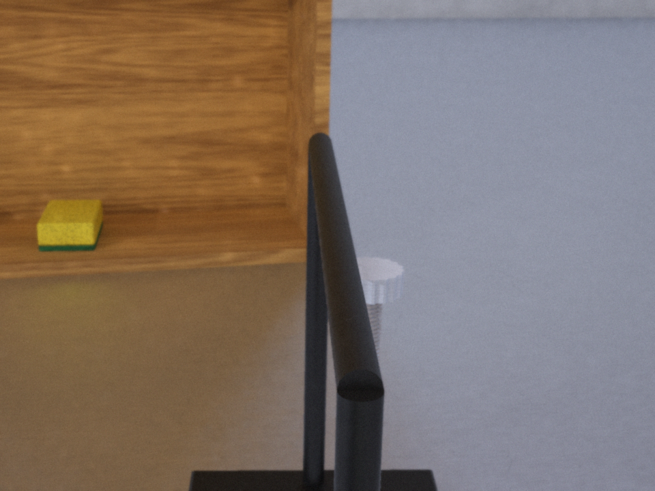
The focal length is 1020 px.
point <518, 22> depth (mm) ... 3279
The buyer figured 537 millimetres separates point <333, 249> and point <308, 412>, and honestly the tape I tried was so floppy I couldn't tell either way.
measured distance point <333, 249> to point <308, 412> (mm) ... 266
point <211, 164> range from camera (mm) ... 1193
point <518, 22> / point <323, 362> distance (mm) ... 2833
